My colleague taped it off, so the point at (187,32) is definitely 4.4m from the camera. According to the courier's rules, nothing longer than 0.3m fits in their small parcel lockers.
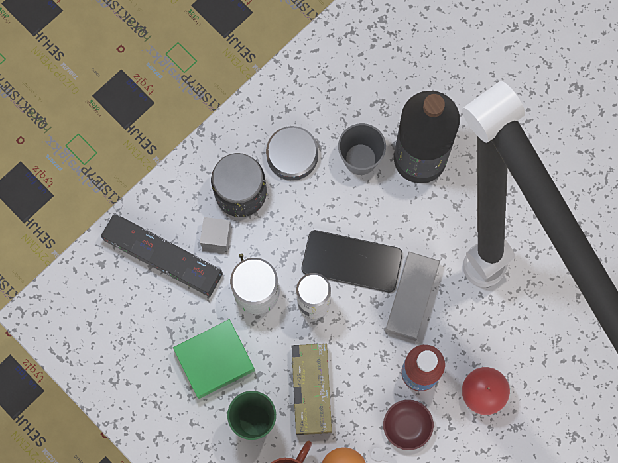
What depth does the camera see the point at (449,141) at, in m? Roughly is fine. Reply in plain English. Depth: 3m.
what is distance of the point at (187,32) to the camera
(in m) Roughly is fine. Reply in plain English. That's 4.4m.
